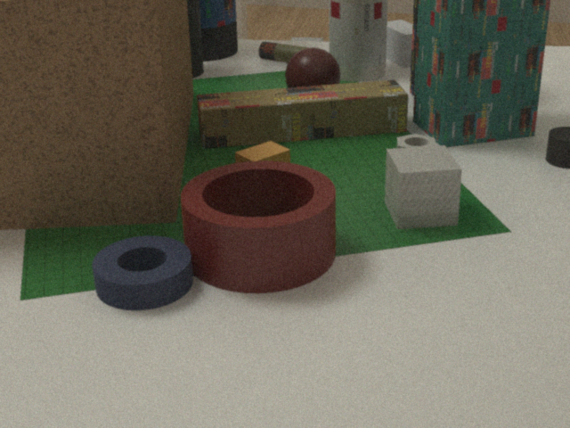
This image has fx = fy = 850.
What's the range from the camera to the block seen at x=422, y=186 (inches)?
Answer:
Roughly 24 inches
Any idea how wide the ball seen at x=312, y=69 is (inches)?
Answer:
Roughly 2 inches
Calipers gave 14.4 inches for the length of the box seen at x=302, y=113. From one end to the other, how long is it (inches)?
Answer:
14.4 inches
